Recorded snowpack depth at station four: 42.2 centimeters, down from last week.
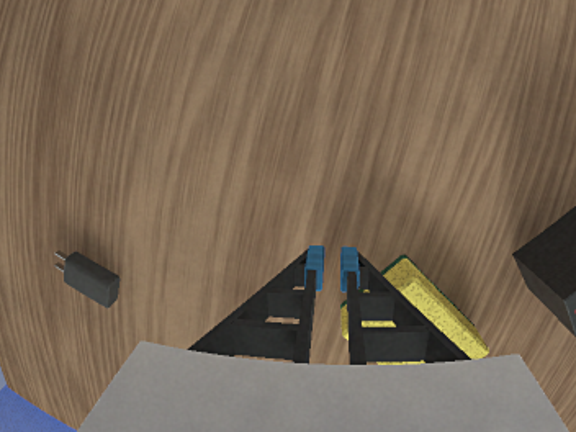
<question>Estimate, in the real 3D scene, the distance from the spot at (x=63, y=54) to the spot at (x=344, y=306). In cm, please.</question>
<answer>~29.1 centimeters</answer>
